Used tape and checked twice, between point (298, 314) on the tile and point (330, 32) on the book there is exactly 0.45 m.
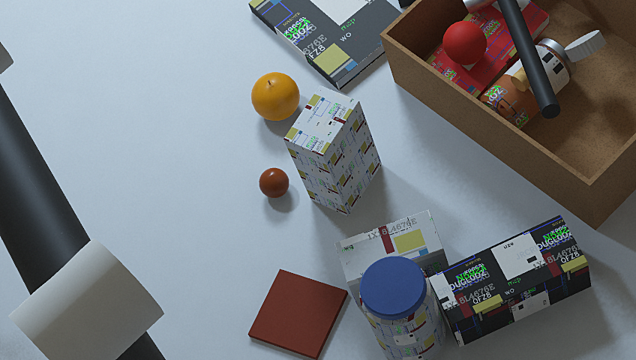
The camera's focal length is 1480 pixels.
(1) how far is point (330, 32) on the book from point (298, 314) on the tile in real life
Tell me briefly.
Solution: No need to estimate: it's 0.45 m.
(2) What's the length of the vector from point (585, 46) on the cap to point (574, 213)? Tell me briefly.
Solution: I get 0.22 m.
